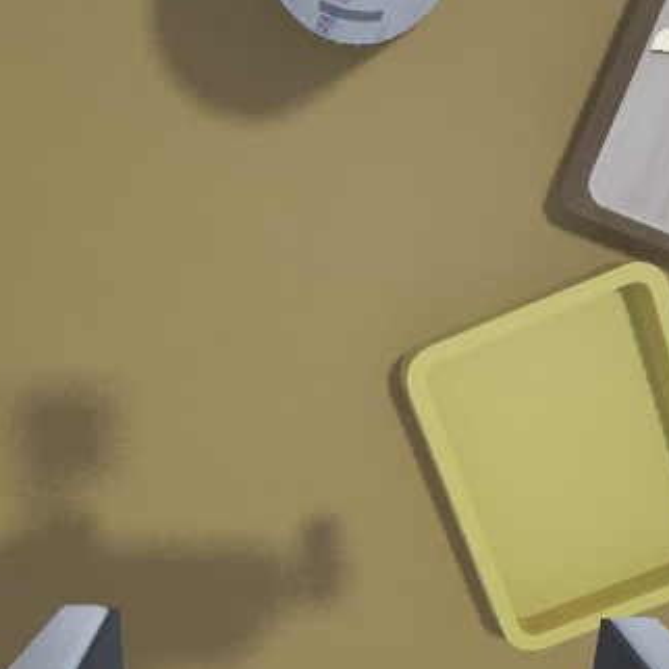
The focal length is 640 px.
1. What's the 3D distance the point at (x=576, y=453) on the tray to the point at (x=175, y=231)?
18cm
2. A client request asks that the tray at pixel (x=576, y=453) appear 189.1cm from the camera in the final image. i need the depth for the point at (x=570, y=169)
24.7cm
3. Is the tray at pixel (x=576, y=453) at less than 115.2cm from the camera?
Yes
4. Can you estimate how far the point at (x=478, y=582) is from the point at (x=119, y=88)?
23.9cm
